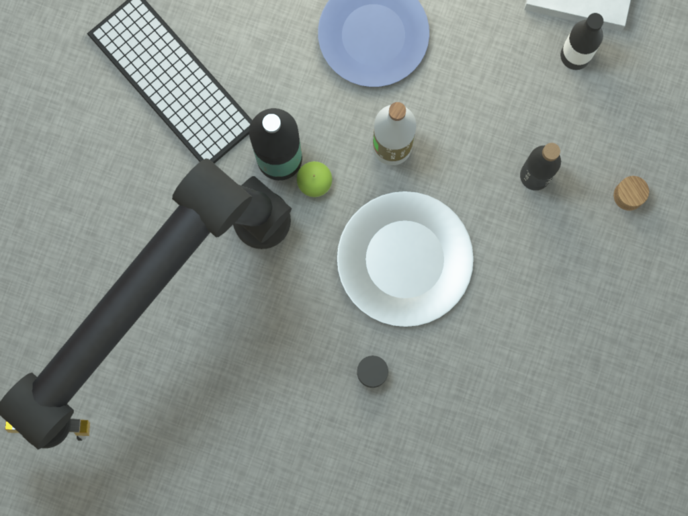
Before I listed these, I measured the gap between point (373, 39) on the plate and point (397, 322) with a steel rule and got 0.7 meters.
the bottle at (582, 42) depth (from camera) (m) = 3.4
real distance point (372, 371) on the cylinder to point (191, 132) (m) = 0.7
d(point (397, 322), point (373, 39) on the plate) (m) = 0.7
